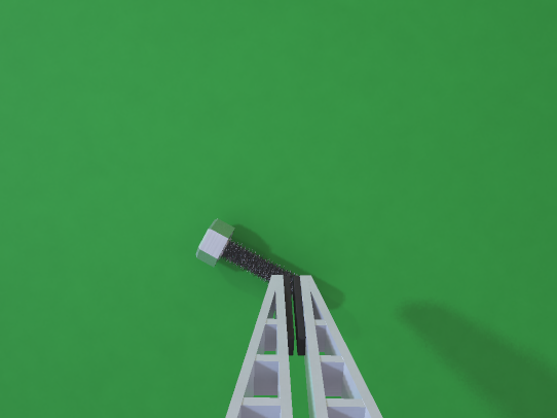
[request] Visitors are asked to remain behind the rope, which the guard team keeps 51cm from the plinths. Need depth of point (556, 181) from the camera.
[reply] 21.4cm
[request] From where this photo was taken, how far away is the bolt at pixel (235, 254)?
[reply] 20.5cm
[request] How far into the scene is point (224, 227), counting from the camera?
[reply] 20.5cm
